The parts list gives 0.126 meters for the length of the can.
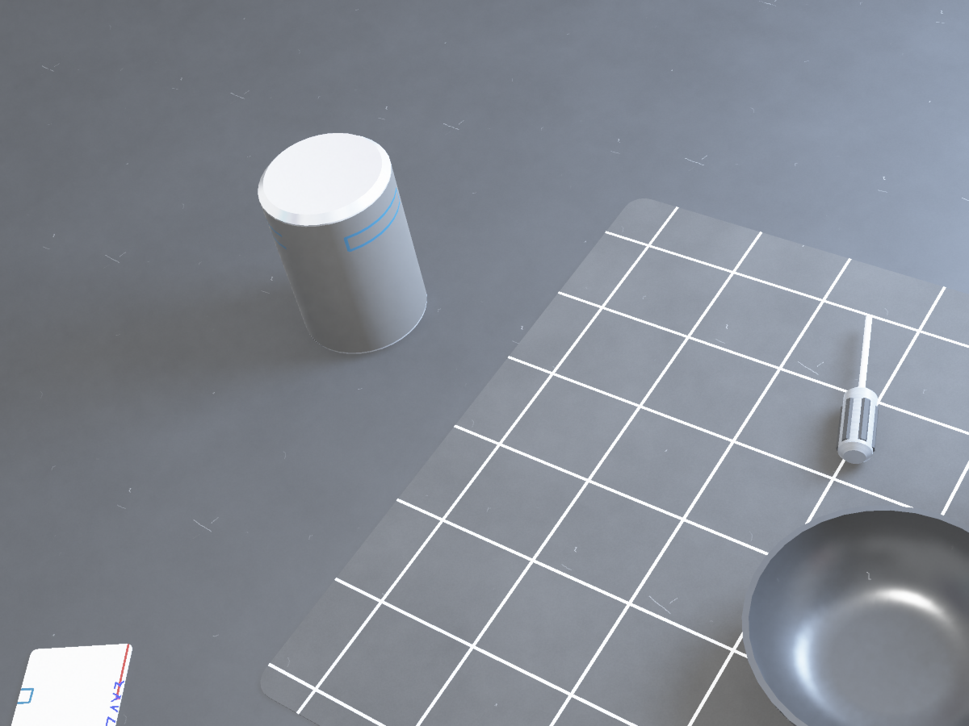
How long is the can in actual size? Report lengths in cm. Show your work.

True span ~ 12.6 cm (as stated)
There's nothing to calculate: the length is 12.6 cm.
